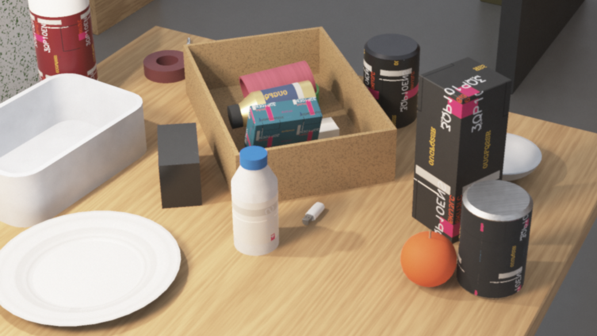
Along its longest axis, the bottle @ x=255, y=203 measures 13 cm.
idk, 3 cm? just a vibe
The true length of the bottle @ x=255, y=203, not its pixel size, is 13 cm.
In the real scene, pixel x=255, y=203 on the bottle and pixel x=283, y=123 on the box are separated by 14 cm, point to point.
